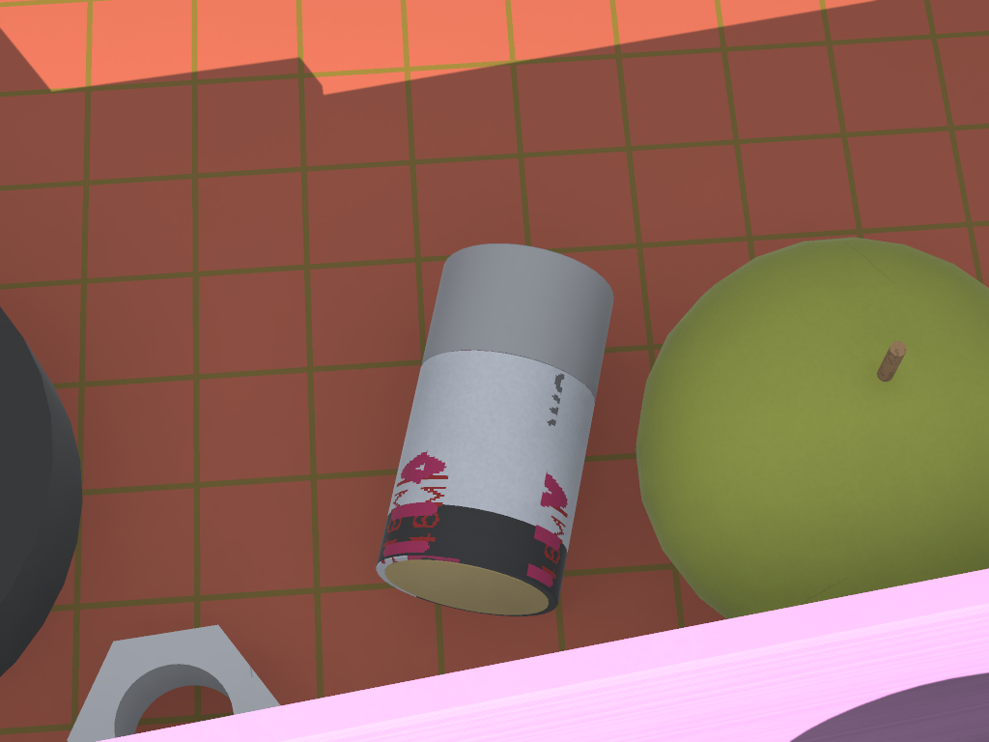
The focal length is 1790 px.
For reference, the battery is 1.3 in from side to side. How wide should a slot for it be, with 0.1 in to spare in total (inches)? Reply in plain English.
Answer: That comes to 1.4 in.
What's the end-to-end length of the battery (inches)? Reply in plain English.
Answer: 2.7 in.
